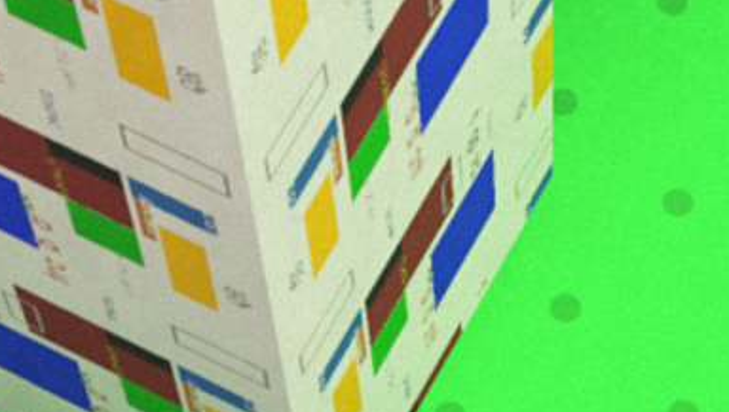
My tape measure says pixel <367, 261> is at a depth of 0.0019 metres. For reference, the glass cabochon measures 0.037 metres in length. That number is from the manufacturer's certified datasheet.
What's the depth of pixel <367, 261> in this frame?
Roughly 0.45 metres. The 0.0019 metres figure must have the wrong number or unit.
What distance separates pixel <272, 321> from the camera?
0.421 metres
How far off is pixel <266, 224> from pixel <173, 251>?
0.022 metres
